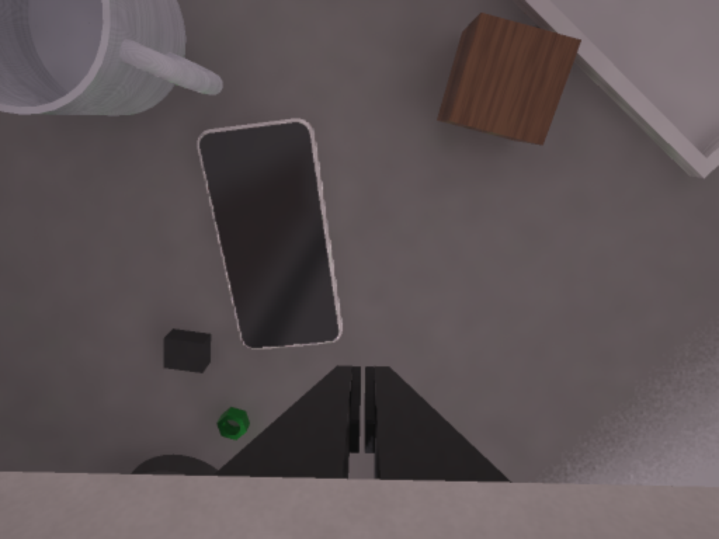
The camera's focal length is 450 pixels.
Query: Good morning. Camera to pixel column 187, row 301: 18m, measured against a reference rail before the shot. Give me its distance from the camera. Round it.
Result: I think there's been a mix-up: it looks like 0.3m, not 18m.
